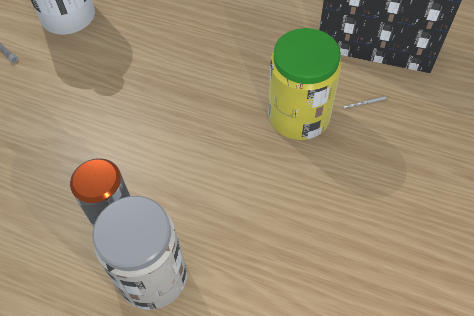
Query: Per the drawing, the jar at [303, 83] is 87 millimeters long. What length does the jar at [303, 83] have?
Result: 87 millimeters
